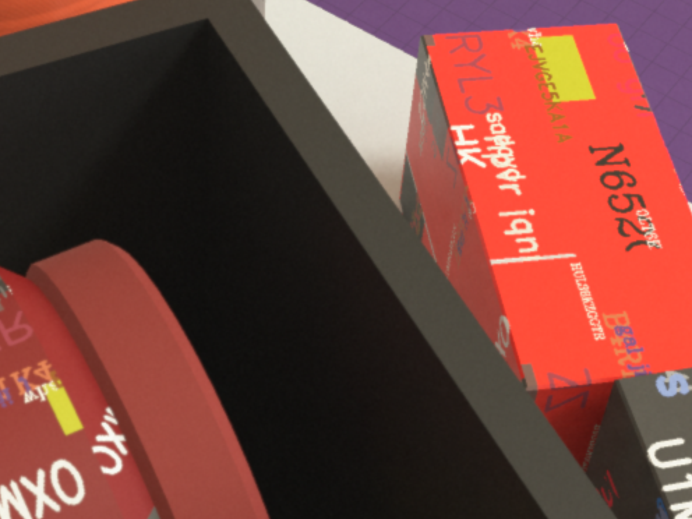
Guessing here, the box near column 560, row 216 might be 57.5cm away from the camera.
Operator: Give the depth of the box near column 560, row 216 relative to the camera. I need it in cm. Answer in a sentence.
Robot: Relative to the camera, the box near column 560, row 216 sits at a depth of 48.9cm.
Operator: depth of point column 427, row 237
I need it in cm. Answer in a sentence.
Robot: In camera coordinates, point column 427, row 237 has a depth of 55cm.
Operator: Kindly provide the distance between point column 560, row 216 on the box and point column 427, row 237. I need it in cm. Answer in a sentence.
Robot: The 3D distance between point column 560, row 216 on the box and point column 427, row 237 comes to 7cm.
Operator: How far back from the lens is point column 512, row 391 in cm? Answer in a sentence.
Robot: Measured from the camera, point column 512, row 391 is 26.6cm away.
